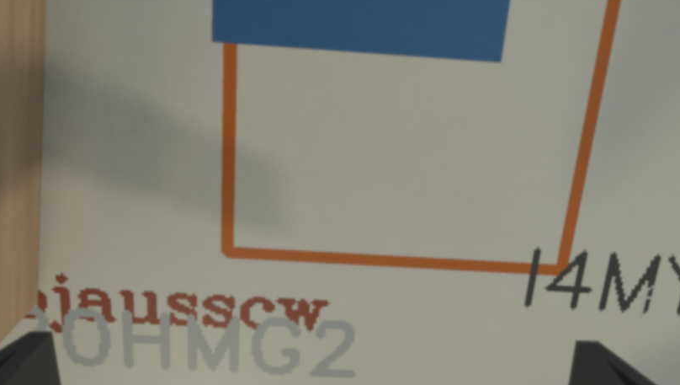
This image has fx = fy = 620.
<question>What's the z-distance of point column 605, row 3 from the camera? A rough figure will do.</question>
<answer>~10 centimetres</answer>
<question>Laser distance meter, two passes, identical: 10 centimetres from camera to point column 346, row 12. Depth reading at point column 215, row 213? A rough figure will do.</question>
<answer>~11 centimetres</answer>
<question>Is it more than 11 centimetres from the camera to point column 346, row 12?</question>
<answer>nope</answer>
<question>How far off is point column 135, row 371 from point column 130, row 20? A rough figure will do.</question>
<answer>~7 centimetres</answer>
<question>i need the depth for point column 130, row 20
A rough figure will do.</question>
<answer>~10 centimetres</answer>
